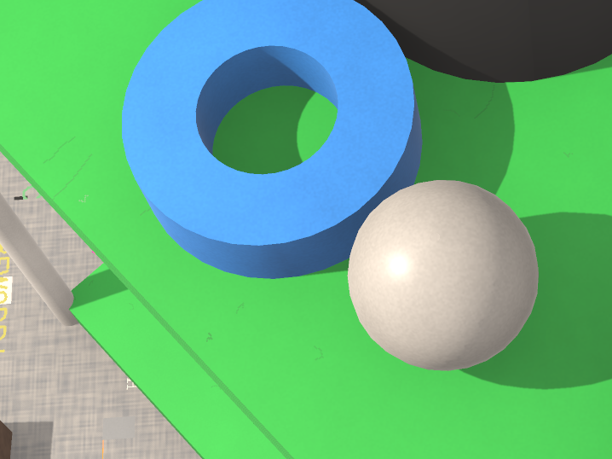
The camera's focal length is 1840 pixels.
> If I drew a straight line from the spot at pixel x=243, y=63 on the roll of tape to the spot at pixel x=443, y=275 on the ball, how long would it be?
Approximately 83 mm
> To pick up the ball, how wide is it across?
Approximately 39 mm
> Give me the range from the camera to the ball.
Approximately 365 mm
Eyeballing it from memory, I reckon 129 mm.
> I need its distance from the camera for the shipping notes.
Approximately 365 mm
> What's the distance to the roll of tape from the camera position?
Approximately 419 mm
